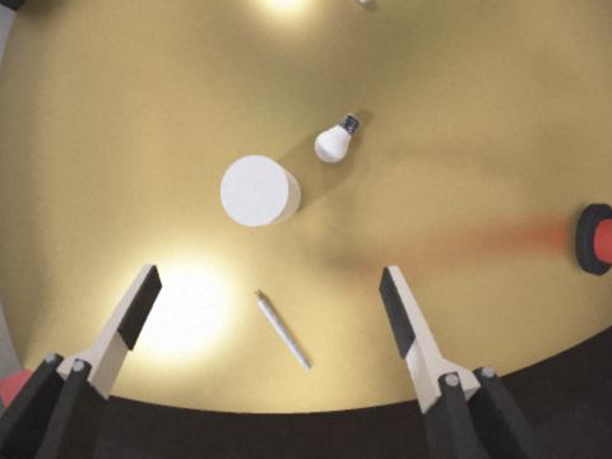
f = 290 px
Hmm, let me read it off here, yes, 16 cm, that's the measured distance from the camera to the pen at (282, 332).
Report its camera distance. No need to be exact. 16 cm.
